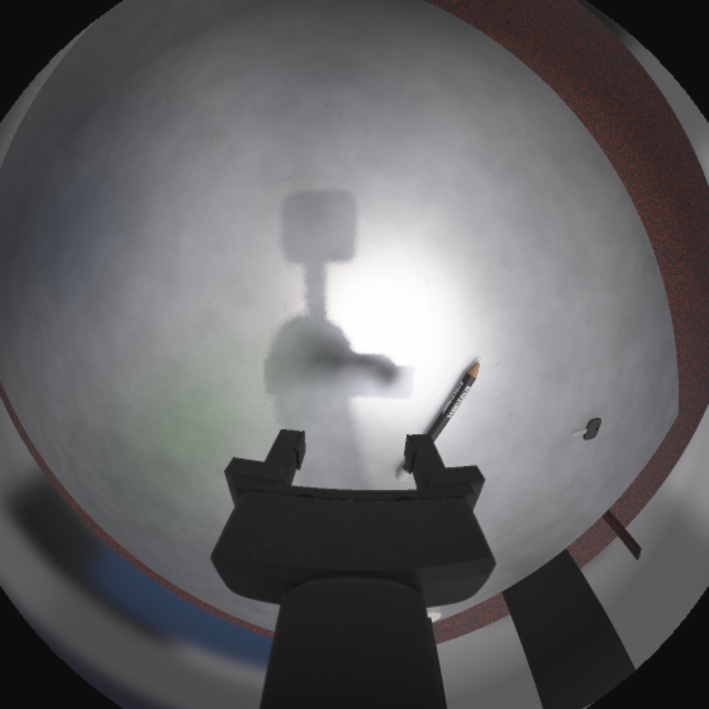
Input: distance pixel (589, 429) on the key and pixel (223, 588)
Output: 62 centimeters
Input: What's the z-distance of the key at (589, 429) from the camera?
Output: 20.6 centimeters
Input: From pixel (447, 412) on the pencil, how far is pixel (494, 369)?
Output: 5.2 centimeters
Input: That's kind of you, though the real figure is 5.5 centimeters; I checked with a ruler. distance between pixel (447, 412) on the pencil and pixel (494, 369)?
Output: 5.5 centimeters
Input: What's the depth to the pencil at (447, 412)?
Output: 20 centimeters
